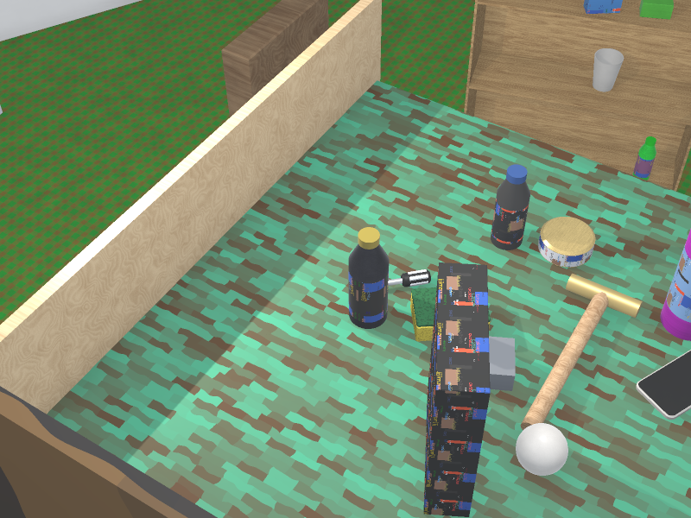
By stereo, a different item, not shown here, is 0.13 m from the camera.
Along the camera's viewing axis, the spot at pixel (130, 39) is 3.536 m out.
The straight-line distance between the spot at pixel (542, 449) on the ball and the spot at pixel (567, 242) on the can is 0.398 m.
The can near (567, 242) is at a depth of 1.516 m.
